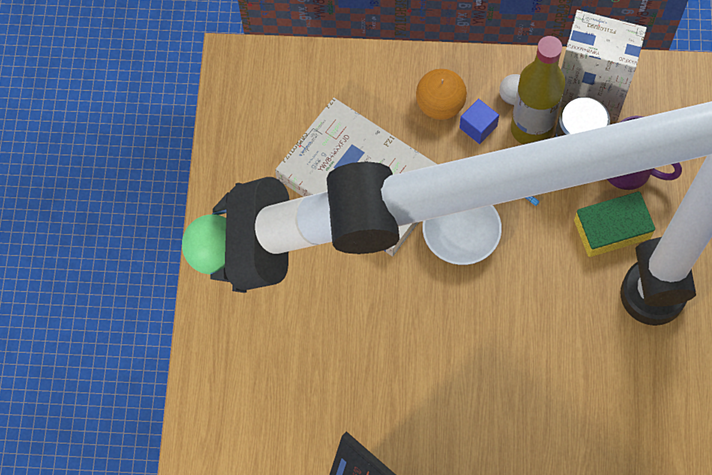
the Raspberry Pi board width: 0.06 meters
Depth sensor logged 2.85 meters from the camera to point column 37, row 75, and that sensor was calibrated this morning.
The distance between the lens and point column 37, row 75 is 2.85 meters.
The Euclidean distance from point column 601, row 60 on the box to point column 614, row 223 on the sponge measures 0.22 meters.
